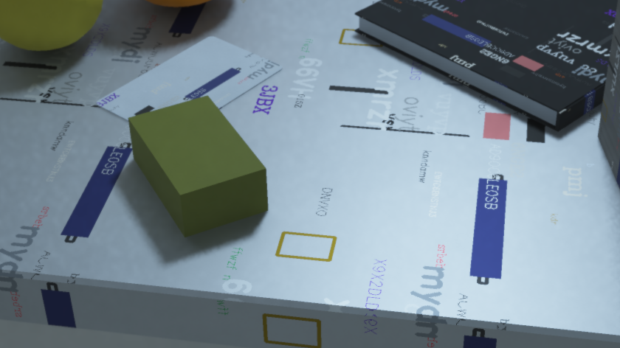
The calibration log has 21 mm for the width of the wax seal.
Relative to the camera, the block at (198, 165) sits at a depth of 514 mm.
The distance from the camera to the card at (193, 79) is 614 mm.
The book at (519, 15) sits 634 mm from the camera.
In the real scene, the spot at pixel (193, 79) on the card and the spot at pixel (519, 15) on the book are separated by 179 mm, point to point.
